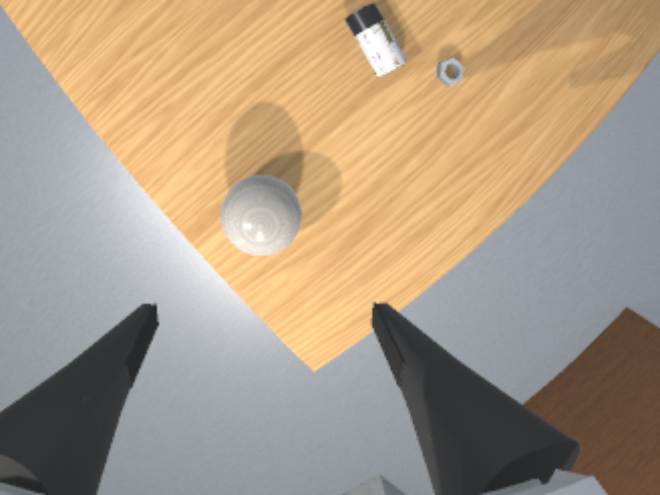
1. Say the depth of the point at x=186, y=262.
1162 mm
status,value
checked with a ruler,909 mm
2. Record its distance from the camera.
909 mm
